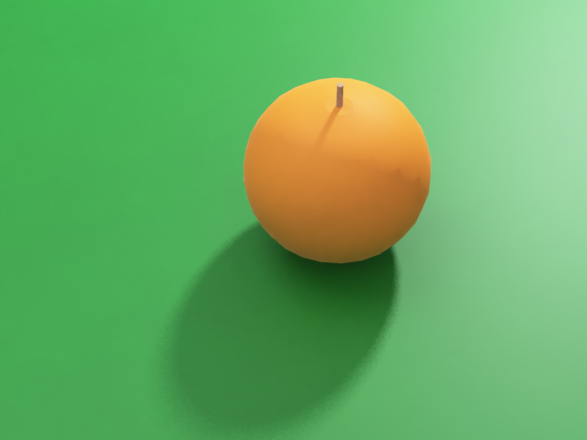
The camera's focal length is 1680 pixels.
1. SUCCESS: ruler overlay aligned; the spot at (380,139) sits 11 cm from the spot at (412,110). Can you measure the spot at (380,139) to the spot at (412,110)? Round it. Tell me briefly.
I get 11 cm.
